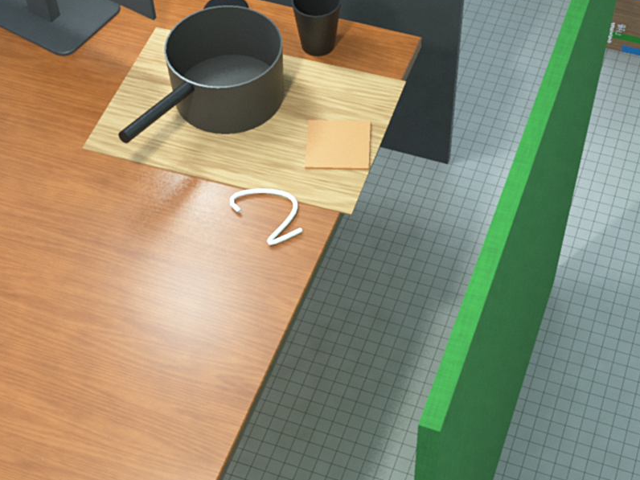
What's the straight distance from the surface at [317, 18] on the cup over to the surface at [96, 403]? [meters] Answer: Roughly 0.77 meters.
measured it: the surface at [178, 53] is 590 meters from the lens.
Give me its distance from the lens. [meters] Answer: I think there's been a mix-up: it looks like 2.05 meters, not 590 meters.
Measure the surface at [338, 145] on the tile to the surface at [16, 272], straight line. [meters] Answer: My estimate is 0.56 meters.
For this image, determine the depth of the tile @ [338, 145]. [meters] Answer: Maybe 1.98 meters.
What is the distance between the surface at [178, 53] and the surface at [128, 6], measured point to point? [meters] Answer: approx 0.12 meters
